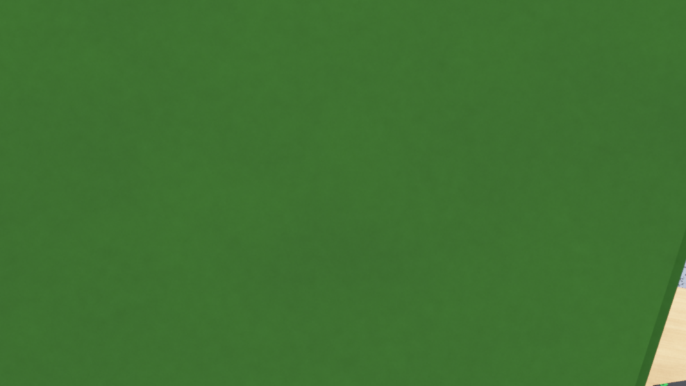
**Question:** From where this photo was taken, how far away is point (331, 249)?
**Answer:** 16.4 inches

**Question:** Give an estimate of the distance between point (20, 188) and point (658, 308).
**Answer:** 5.4 inches

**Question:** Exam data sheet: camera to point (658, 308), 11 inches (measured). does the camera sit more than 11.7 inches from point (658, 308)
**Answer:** No

